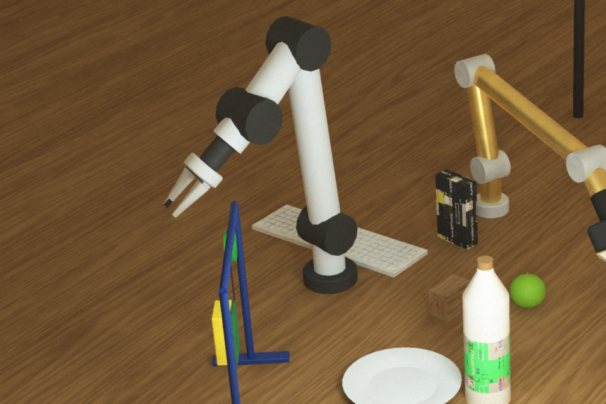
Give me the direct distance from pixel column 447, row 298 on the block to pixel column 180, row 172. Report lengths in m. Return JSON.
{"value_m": 1.1}

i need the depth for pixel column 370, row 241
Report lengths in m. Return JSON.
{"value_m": 3.5}

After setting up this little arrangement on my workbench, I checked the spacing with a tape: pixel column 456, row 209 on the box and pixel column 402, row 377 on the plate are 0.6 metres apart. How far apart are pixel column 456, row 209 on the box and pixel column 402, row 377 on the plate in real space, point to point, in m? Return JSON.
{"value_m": 0.6}

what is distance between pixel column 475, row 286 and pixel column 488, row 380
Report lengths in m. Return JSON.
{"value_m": 0.2}

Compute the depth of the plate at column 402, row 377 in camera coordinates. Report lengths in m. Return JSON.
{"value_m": 3.1}

